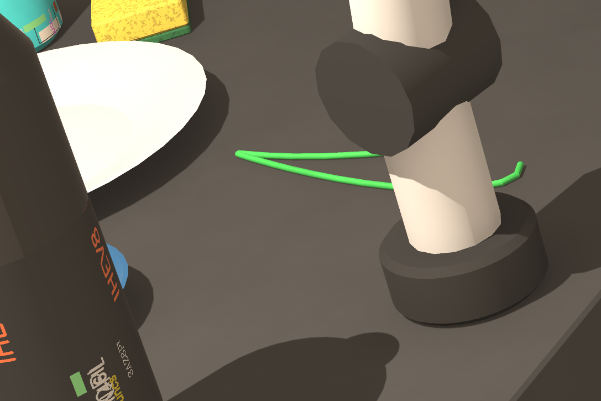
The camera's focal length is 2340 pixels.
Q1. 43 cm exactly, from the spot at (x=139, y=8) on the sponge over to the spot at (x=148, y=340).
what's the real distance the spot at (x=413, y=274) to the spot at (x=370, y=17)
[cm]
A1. 13.9 cm

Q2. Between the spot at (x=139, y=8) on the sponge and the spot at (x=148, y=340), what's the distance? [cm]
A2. 43 cm

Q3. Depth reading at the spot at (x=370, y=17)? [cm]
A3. 113.2 cm

